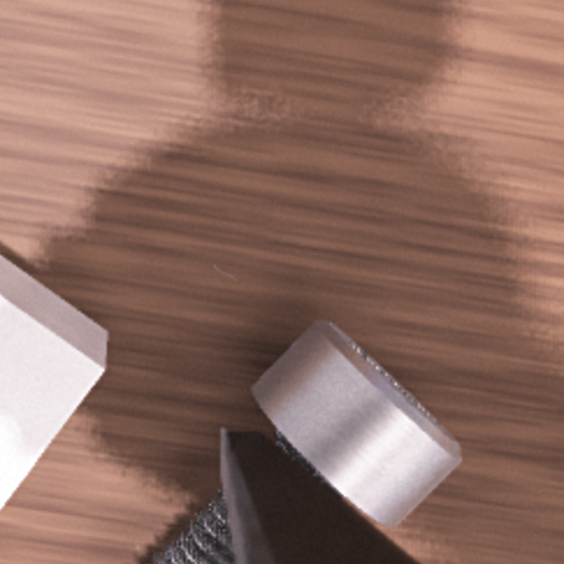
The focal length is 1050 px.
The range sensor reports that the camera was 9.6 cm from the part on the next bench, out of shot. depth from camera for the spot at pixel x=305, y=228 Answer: 21.9 cm
